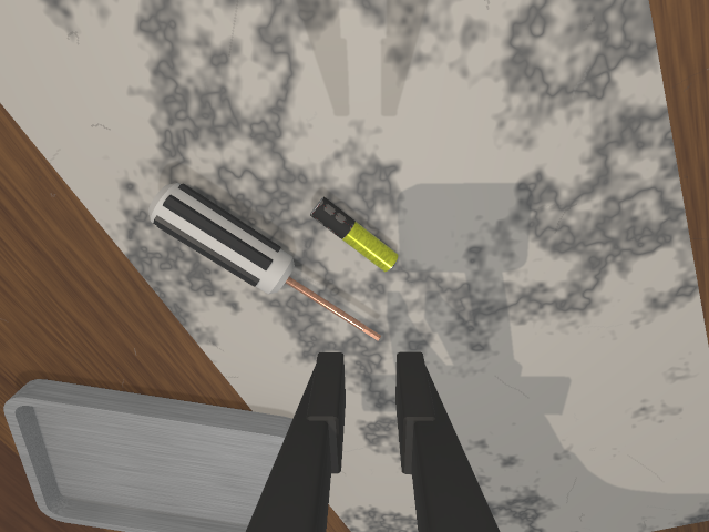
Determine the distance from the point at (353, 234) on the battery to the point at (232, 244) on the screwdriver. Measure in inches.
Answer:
approx. 2.1 in
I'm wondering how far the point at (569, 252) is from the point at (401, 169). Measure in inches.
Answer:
approx. 3.5 in
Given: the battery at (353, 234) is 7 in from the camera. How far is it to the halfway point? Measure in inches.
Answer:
3.5 in
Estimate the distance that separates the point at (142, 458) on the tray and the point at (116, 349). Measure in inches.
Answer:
approx. 3.5 in
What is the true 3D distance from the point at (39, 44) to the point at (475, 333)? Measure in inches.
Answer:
approx. 9.1 in
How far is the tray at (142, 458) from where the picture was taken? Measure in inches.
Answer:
approx. 10.6 in
